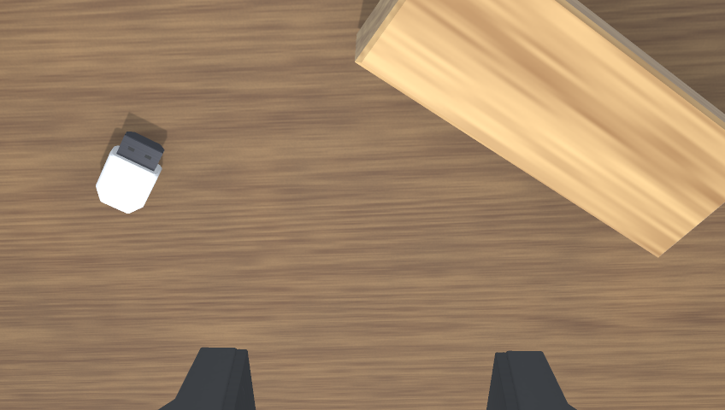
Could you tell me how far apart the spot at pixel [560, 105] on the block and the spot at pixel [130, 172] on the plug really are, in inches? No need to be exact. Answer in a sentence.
The Euclidean distance from the spot at pixel [560, 105] on the block to the spot at pixel [130, 172] on the plug measures 6 inches.

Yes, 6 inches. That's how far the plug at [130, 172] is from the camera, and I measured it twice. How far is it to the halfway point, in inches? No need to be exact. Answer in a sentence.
It works out to 3 inches.

